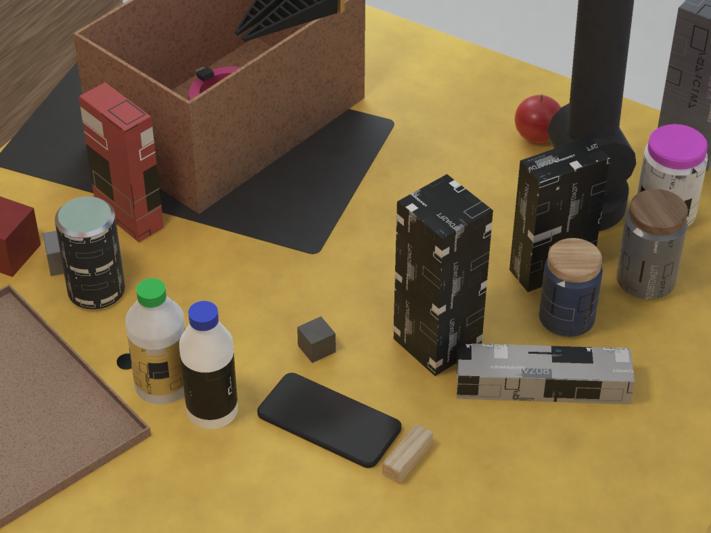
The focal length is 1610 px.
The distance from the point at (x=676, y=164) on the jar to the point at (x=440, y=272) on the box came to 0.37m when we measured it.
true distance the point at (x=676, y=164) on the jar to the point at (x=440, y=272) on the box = 0.37m.
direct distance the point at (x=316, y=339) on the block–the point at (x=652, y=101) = 1.58m.
